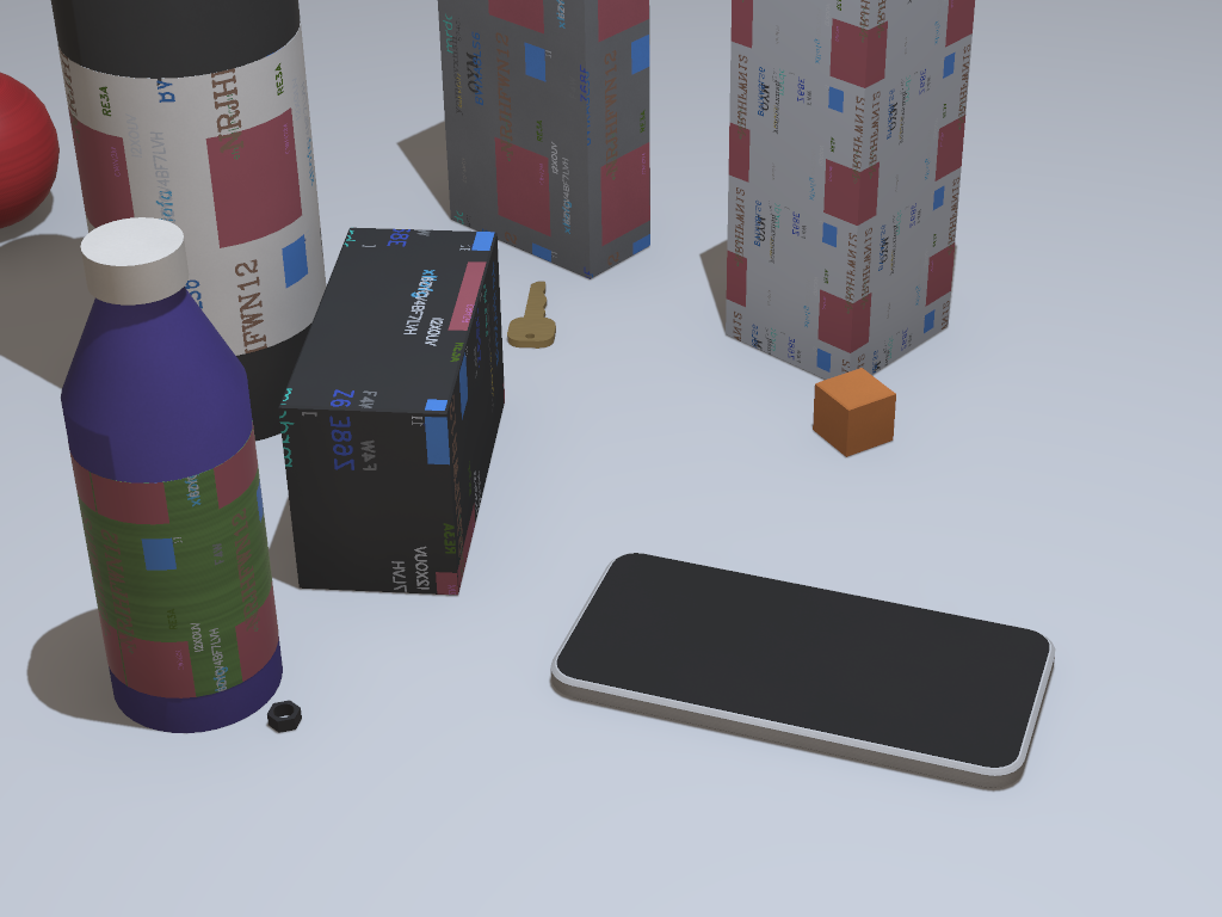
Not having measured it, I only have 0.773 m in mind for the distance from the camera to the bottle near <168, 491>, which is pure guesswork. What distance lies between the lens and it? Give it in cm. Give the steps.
Actual size ≈ 5.5 cm
Opposite edges: (77, 489), (257, 459)
Size in pixels = √((257 − 77)² + (489 − 459)²) = 182 px
Focal length ≈ 2230 px
Depth = focal length × actual size / size in pixels = 2230 × 5.5 / 182 = 67.4 cm
